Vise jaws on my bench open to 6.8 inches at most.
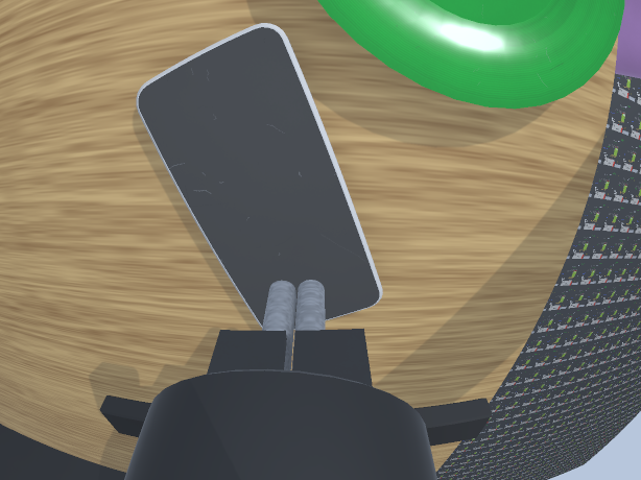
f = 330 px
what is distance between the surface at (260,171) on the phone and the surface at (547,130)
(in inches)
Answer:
Around 5.7 inches.
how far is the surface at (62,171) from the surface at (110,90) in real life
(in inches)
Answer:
Around 2.2 inches.
